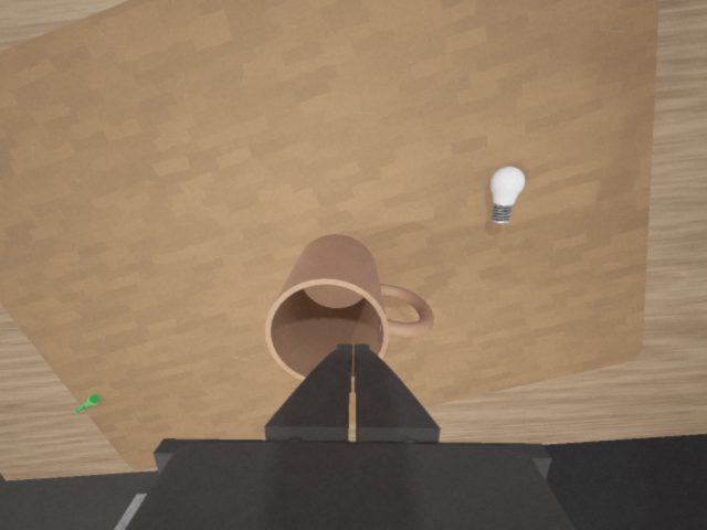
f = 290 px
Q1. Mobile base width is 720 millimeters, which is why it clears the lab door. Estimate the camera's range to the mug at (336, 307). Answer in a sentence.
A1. The distance between the lens and the mug at (336, 307) is 262 millimeters.

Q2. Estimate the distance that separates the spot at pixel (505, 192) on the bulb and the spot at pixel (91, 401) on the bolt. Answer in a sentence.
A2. Between the spot at pixel (505, 192) on the bulb and the spot at pixel (91, 401) on the bolt, the distance is 423 millimeters.

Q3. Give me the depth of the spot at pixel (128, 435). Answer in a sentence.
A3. The camera sees the spot at pixel (128, 435) at a depth of 320 millimeters.

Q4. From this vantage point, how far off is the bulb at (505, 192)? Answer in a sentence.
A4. The bulb at (505, 192) has a depth from the camera of 212 millimeters.

